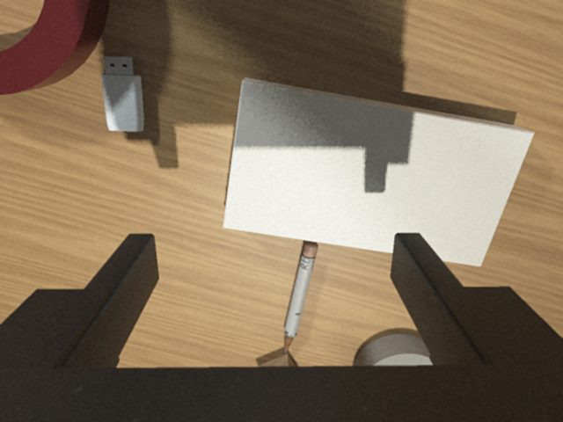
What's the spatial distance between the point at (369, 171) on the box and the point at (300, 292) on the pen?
approx. 8.9 centimeters
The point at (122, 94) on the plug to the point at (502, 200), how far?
approx. 20.8 centimeters
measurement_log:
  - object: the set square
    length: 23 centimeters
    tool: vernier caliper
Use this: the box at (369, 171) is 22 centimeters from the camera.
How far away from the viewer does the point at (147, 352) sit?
approx. 29.1 centimeters
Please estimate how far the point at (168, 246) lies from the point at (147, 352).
approx. 8.6 centimeters
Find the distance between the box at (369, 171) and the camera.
22 centimeters
